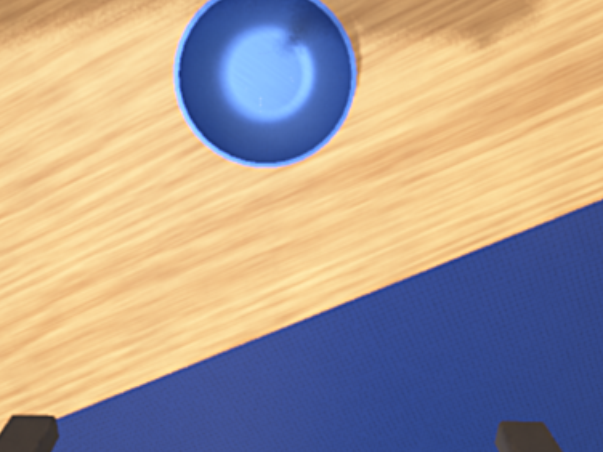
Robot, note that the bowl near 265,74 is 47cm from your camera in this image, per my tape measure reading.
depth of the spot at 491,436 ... 195cm
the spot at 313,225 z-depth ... 54cm
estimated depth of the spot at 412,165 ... 52cm
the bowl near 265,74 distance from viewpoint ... 47cm
